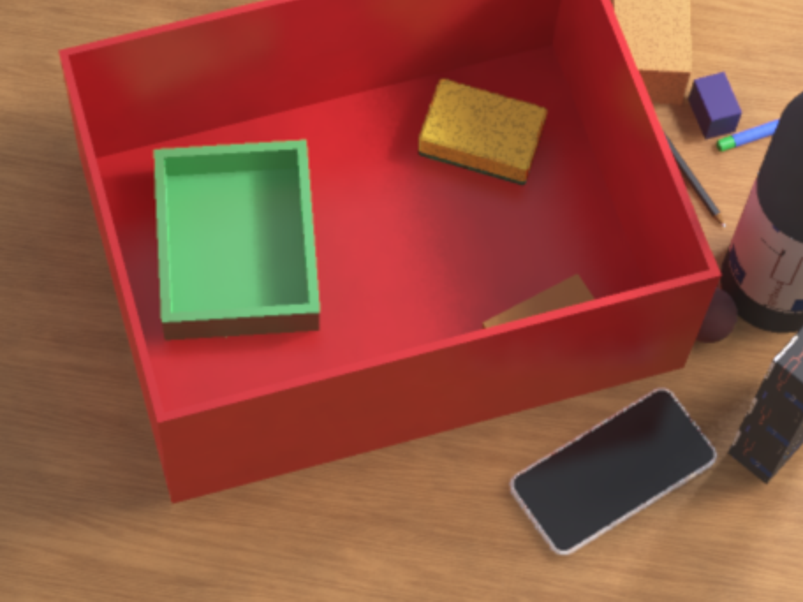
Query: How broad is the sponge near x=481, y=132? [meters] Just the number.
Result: 0.09
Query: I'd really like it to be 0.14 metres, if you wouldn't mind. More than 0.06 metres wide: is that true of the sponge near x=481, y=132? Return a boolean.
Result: True
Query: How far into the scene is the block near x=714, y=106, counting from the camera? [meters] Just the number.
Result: 1.74
